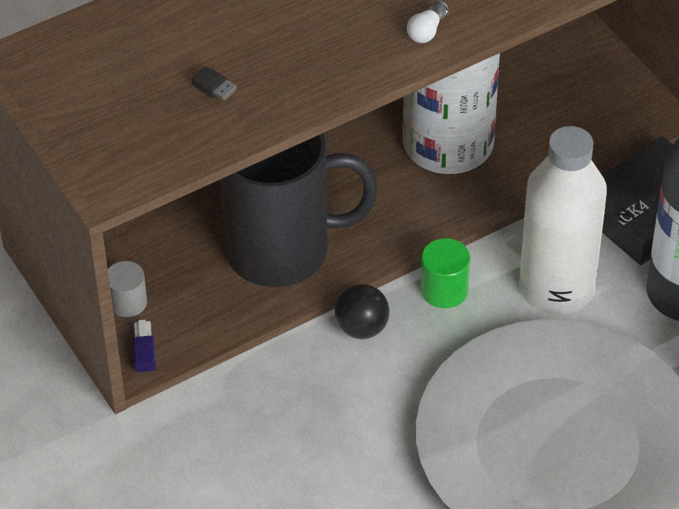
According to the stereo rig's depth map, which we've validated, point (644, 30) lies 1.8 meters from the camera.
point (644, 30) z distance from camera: 1.8 meters
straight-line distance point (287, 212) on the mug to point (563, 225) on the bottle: 0.2 meters
